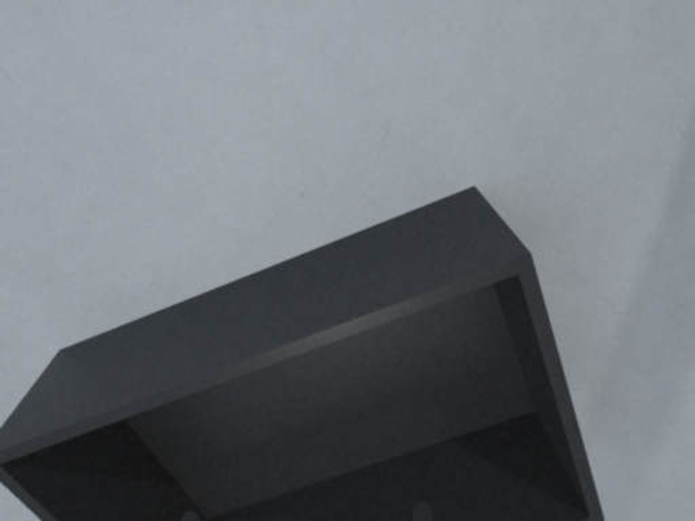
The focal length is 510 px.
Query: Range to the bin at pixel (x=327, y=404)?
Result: Approx. 12.4 inches.
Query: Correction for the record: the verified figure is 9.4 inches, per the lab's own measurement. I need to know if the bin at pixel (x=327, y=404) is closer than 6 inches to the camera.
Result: Nope.
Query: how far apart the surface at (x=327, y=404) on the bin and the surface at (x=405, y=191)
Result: Approx. 4.2 inches.
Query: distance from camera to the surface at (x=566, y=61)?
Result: Approx. 7 inches.
